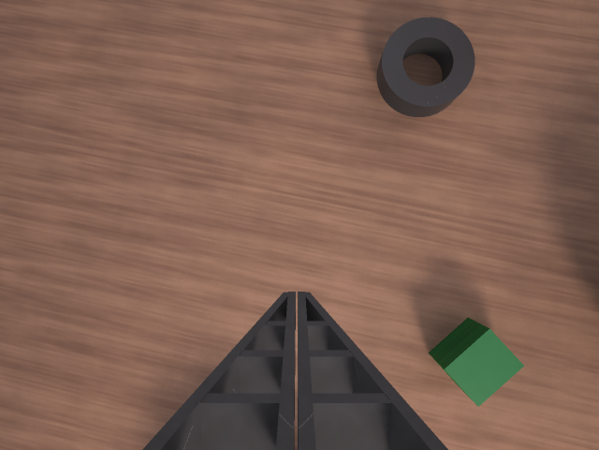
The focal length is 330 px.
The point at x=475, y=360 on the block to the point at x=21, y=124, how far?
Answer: 35.2 centimetres
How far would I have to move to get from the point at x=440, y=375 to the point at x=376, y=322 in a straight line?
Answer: 5.5 centimetres
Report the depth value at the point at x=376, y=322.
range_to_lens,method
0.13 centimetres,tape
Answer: 0.13 centimetres can't be right. It looks like about 22.7 centimetres.
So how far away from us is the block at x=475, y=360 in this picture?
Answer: 19.5 centimetres
